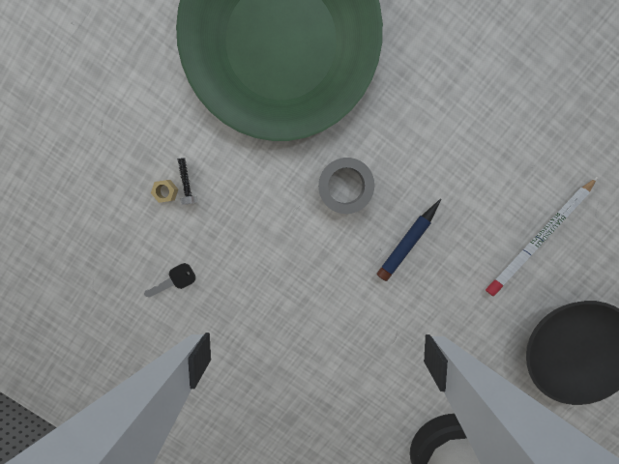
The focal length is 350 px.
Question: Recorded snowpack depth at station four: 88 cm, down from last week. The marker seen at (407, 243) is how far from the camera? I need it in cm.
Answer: around 31.8 cm

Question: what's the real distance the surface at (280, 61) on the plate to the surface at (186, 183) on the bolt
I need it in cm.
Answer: around 13.6 cm

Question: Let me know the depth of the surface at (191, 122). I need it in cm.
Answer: around 31.7 cm

